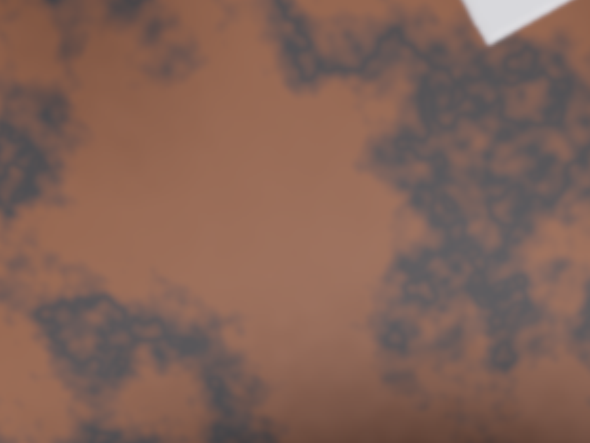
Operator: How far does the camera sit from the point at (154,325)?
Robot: Its depth is about 0.13 meters.
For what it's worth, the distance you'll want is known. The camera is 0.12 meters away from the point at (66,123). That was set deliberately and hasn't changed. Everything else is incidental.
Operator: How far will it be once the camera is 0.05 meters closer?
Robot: That would be 0.07 meters.
